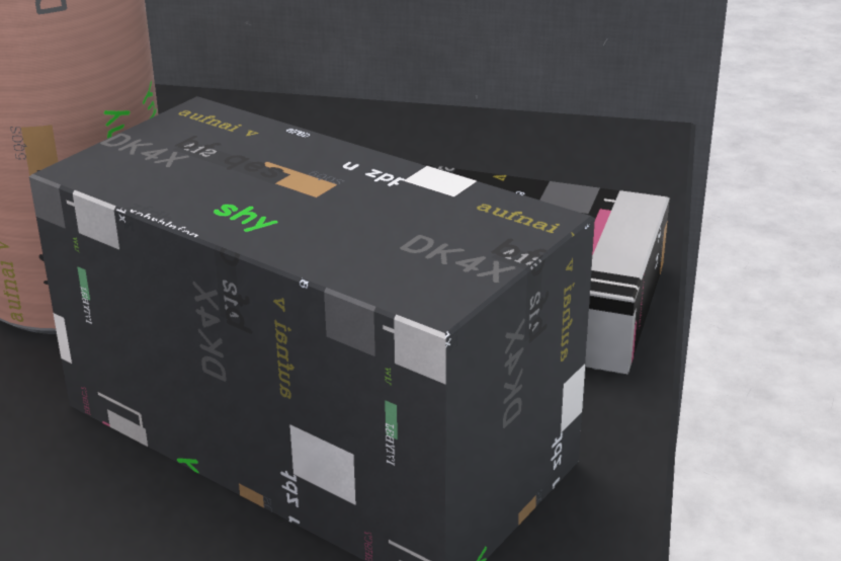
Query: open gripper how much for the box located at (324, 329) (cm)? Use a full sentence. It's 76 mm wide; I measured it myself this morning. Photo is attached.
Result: The span of the box located at (324, 329) from edge to edge is 7.6 centimetres.
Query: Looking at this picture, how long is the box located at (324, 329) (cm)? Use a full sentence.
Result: Along its longest axis, the box located at (324, 329) measures 11.7 centimetres.
